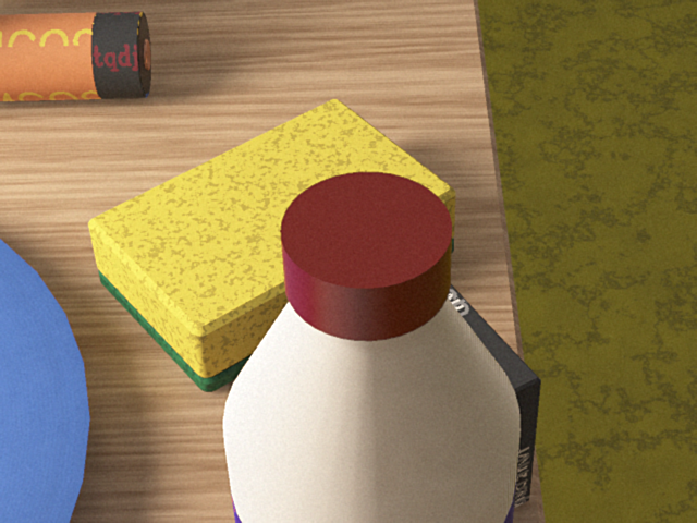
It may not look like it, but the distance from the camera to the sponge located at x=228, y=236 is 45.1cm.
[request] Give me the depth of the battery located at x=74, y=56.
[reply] Depth: 52.8cm.
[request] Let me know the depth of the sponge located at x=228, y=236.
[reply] The answer is 45.1cm.
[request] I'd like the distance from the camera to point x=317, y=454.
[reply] The depth is 25.8cm.
